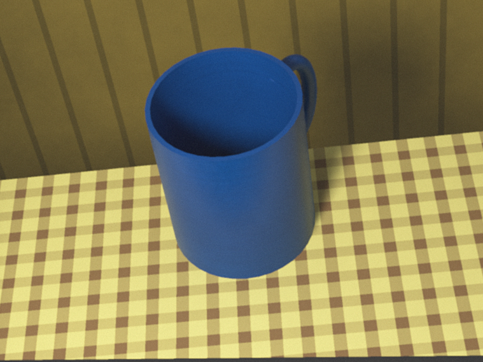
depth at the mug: 25.1 inches
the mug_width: 3.6 inches
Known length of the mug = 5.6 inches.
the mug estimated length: 5.6 inches
